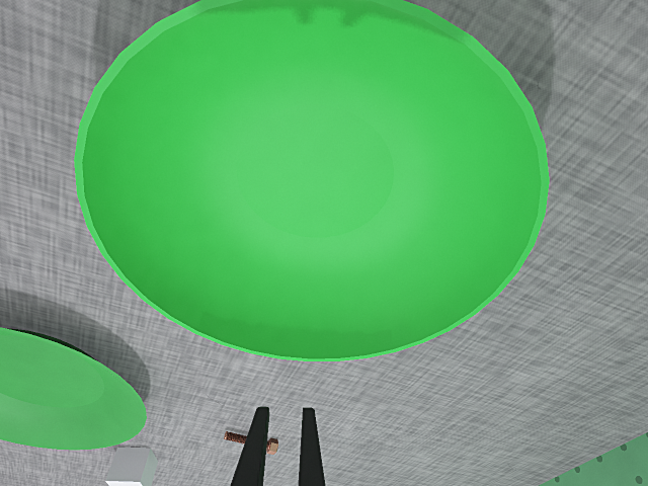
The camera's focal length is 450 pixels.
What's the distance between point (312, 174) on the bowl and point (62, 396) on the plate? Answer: about 320 mm
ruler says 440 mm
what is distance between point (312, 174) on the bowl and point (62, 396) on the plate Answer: 440 mm
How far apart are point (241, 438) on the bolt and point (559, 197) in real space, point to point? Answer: about 480 mm
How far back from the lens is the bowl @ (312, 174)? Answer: about 313 mm
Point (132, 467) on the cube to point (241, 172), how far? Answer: about 511 mm
